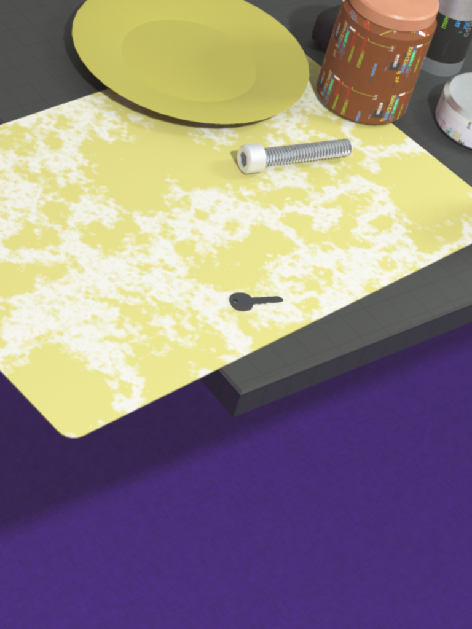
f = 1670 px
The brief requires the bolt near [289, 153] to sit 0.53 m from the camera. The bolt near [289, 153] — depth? 1.43 m.
